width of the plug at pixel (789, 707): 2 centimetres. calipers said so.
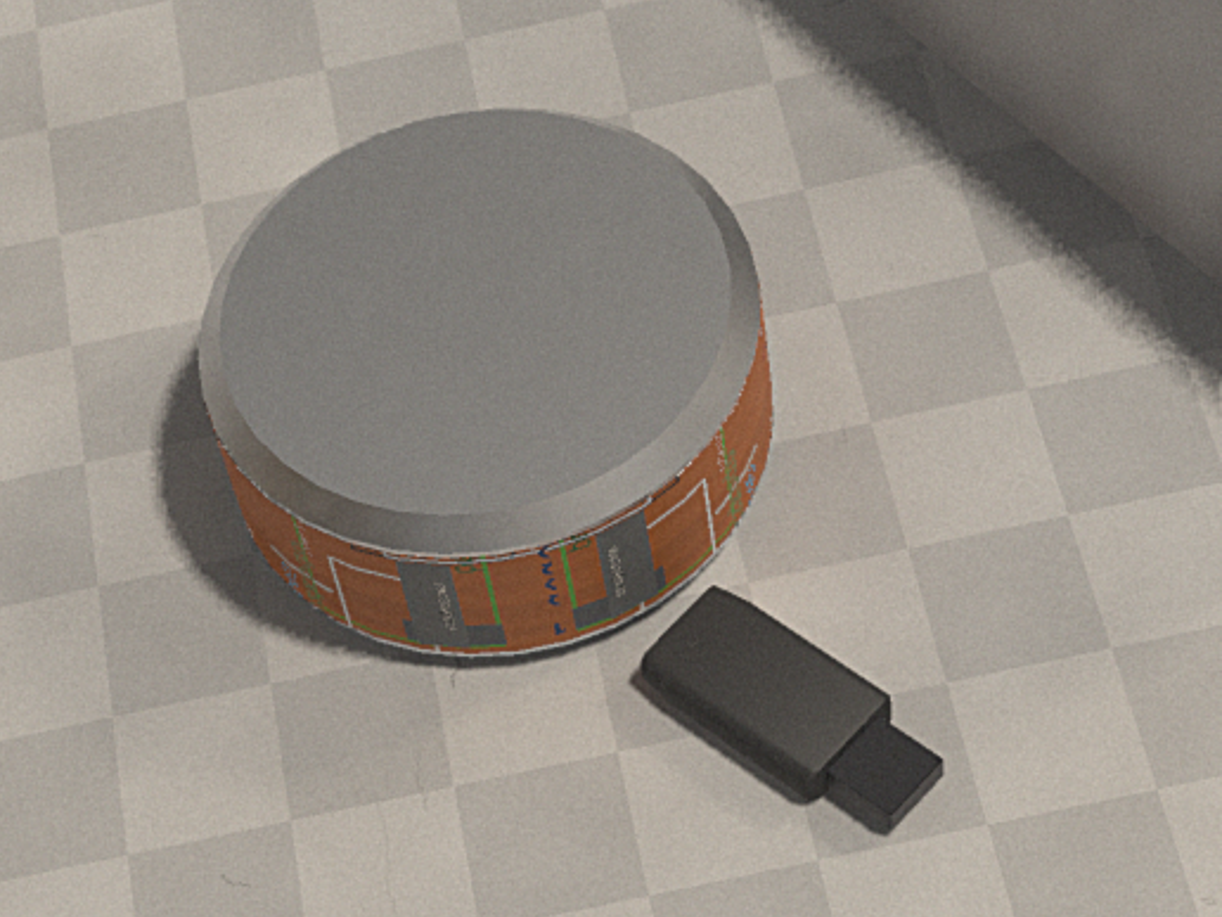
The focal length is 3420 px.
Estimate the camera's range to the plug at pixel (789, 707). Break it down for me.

Real size = 2.0 cm (from the question)
Edge pixels: (758, 766), (832, 656)
Size in pixels = √((832 − 758)² + (766 − 656)²) = 133 px
Depth = focal length × real size ÷ size in pixels = 3420 × 2.0 ÷ 133 = 51.4 cm
